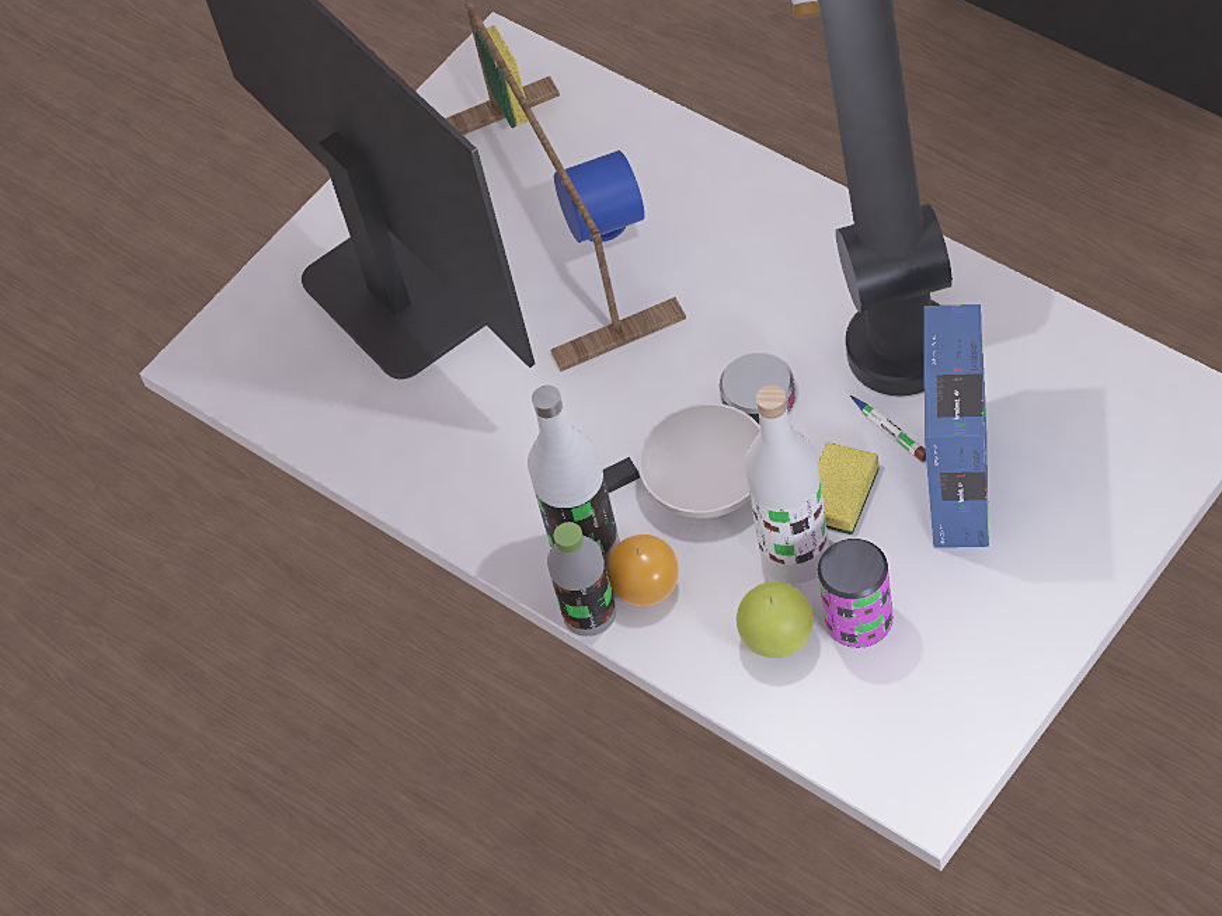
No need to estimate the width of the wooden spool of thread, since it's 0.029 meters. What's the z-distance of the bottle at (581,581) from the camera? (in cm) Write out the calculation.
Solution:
Actual size ≈ 5.8 cm
Edge pixels: (553, 586), (605, 572)
Size in the image = sqrt((605 - 553)^2 + (586 - 572)^2) = 54 px
Focal length ≈ 2860 px
Depth = focal length * actual size / size in the image = 2860 * 5.8 / 54 = 307.2 cm
